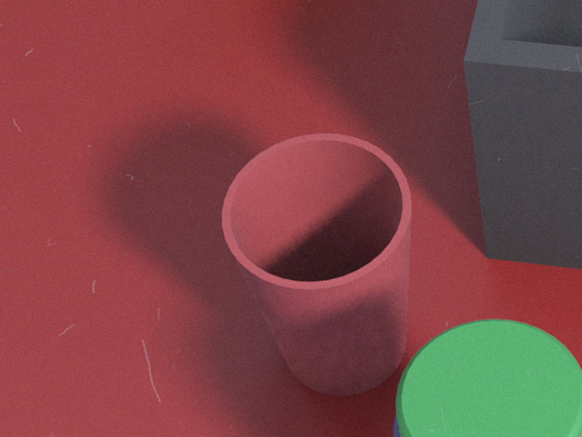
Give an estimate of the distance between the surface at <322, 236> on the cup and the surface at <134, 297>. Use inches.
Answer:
3.4
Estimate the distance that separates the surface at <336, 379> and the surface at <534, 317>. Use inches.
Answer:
3.2
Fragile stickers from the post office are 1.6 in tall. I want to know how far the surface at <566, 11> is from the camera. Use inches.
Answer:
37.6
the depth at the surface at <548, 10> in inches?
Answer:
35.6
